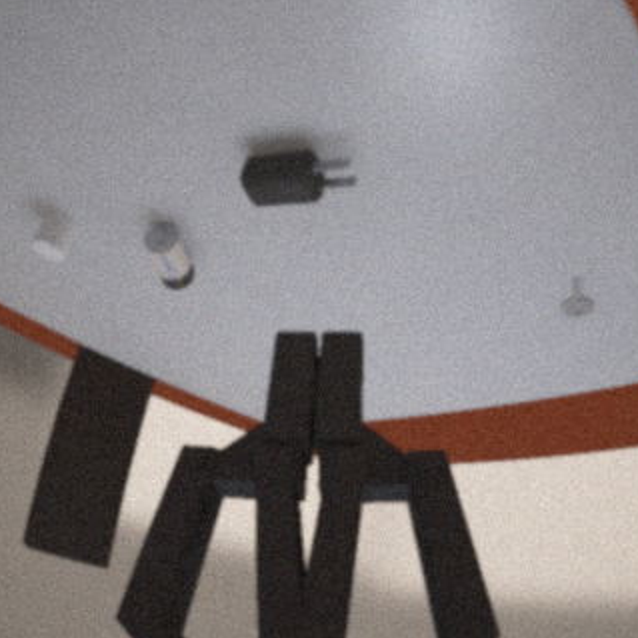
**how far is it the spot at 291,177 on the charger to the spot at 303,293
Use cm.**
approximately 15.8 cm

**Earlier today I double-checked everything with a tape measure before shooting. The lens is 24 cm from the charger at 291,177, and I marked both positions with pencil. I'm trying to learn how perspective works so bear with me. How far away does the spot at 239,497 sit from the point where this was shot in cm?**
approximately 9.8 cm

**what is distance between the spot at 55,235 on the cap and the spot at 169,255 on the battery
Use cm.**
approximately 9.7 cm

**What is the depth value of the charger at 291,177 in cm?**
24 cm

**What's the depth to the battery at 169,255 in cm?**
approximately 32.7 cm

